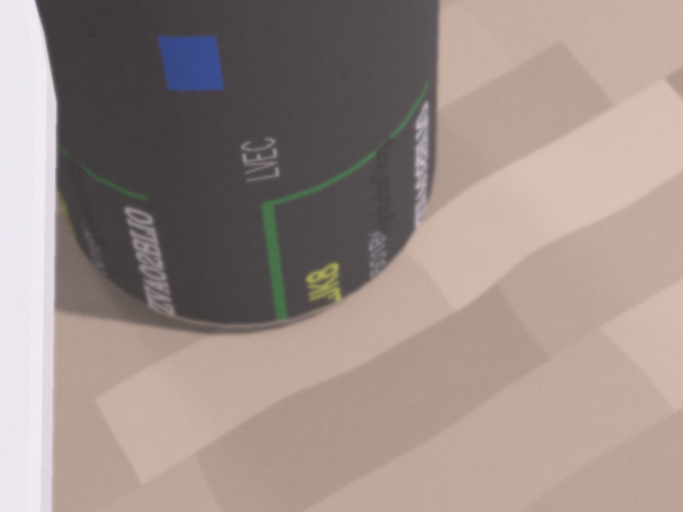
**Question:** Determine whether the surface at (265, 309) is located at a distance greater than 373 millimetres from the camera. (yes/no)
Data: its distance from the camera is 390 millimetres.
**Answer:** yes

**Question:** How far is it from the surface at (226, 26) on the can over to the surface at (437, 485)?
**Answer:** I get 122 millimetres.

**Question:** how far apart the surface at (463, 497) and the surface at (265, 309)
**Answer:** I get 57 millimetres.

